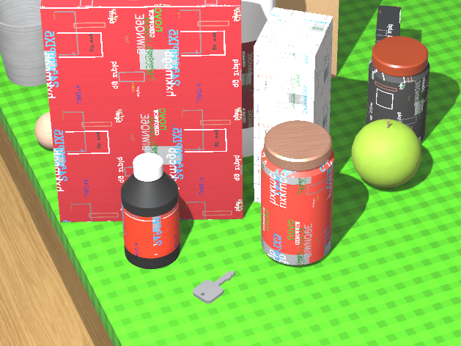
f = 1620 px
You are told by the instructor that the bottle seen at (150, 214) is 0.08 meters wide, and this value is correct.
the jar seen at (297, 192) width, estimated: 0.1 meters
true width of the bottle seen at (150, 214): 0.08 meters
